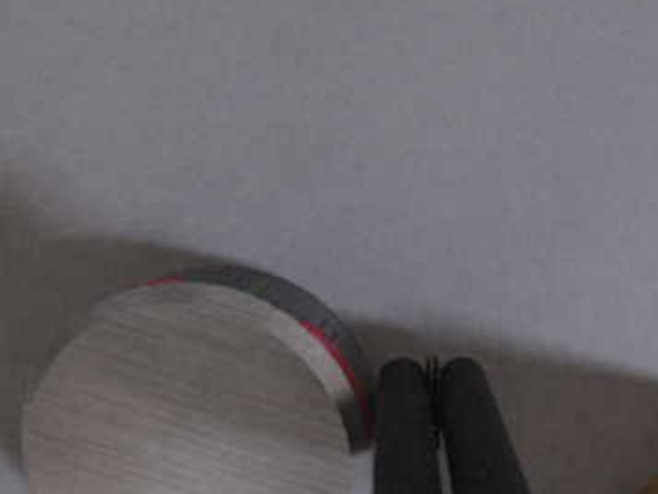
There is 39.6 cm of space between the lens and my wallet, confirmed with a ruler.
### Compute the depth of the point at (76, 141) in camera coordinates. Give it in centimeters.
17.6

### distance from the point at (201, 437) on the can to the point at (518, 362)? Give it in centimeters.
8.3

